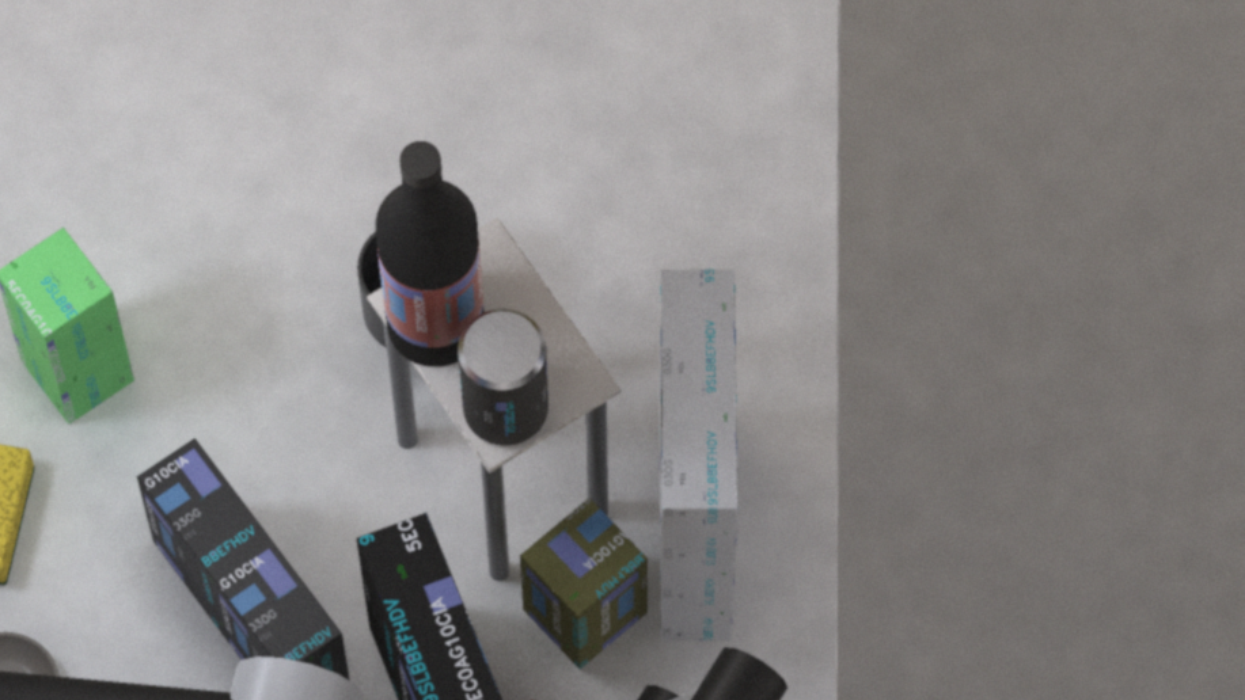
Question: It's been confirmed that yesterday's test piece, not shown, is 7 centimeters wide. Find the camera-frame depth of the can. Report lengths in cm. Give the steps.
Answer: Real size ≈ 6.4 cm
Edge pixels: (460, 379), (546, 375)
Size in pixels = √((546 - 460)² + (379 - 375)²) = 86 px
Focal length ≈ 5130 px
Distance = focal length × real size / size in pixels = 5130 × 6.4 / 86 = 381.8 cm
